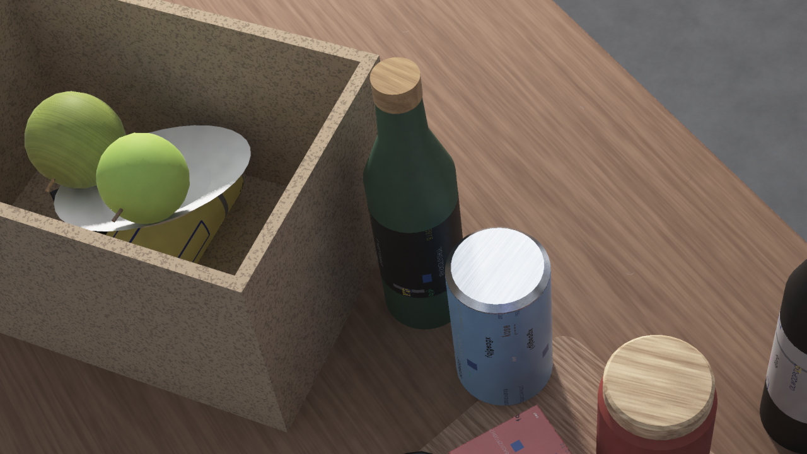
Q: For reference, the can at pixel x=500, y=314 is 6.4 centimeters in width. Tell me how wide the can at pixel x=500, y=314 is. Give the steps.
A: Real size = 6.4 cm (as stated)
There's nothing to calculate: the width is 6.4 cm.
